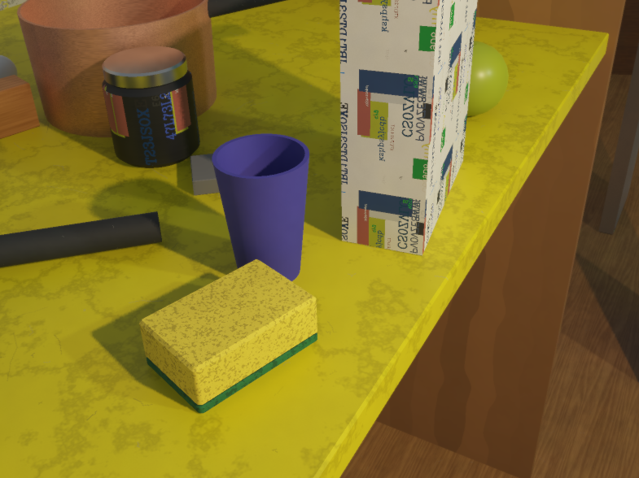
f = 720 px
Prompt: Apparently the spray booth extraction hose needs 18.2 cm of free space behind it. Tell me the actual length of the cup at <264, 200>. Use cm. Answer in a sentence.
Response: That's around 9.1 cm.

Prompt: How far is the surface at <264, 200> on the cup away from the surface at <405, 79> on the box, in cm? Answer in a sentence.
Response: They're about 12.4 cm apart.

